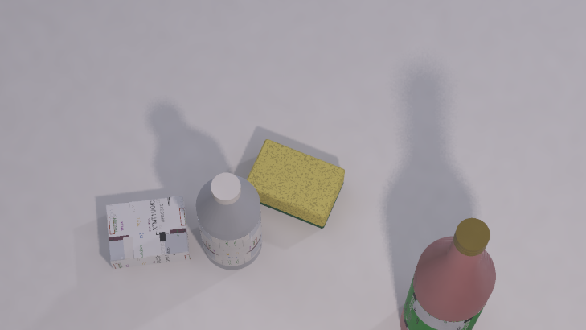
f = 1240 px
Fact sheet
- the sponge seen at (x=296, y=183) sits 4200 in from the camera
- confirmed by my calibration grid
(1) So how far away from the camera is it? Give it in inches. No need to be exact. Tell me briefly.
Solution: About 55 in, going by the photo. Is 4200 in a typo?
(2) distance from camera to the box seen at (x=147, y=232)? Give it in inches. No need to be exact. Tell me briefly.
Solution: Depth: 54 in.
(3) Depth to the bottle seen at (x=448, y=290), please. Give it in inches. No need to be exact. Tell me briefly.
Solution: The camera is 46 in from the bottle seen at (x=448, y=290).
